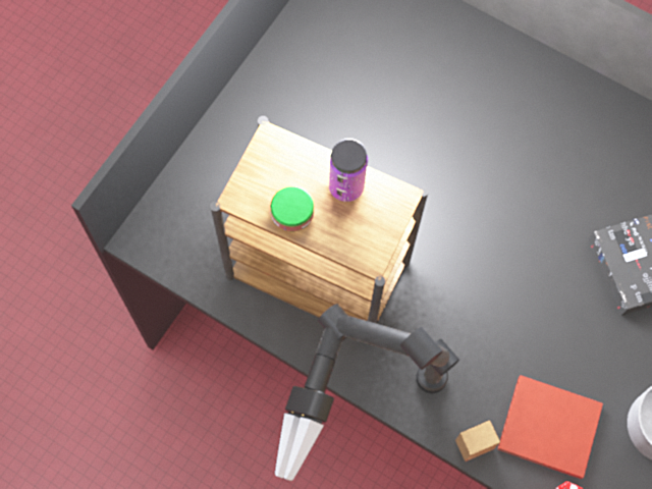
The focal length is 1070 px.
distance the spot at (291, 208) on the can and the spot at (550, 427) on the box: 0.79 metres
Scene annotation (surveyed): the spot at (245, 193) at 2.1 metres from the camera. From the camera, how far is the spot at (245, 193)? 2.1 metres
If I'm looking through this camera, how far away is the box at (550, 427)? 2.35 metres
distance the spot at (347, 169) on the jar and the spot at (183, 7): 2.01 metres
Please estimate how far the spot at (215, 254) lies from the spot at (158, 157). 0.26 metres
